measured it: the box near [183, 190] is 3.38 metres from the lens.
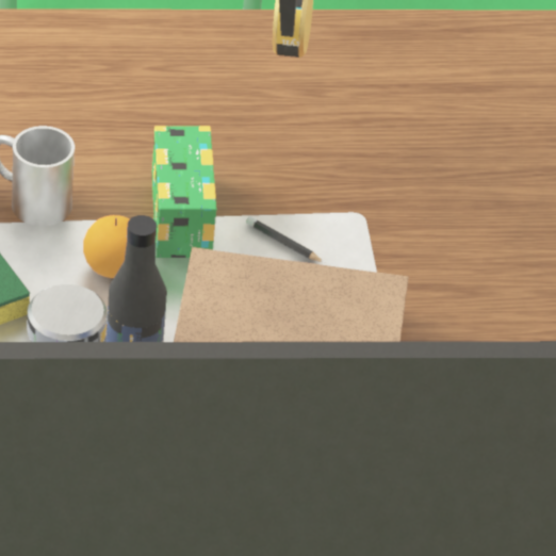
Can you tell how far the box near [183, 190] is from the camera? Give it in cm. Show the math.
Depth: about 338.0 cm, as given
There's nothing to calculate: the depth is 338.0 cm.
